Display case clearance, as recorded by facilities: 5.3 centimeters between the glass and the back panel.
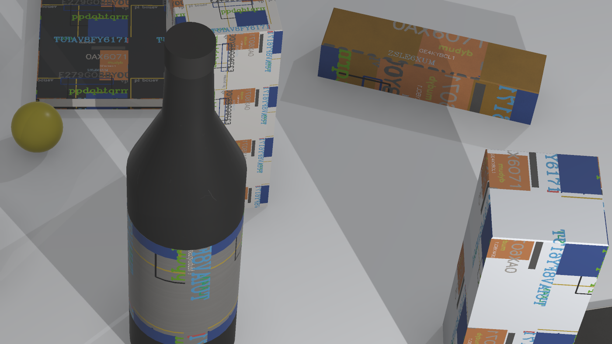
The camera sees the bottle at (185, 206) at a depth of 98.7 centimeters.
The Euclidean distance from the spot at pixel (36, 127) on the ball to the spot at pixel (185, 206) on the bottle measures 27.7 centimeters.
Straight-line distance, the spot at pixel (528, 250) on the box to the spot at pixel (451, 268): 22.7 centimeters.
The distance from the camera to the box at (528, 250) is 98.8 centimeters.
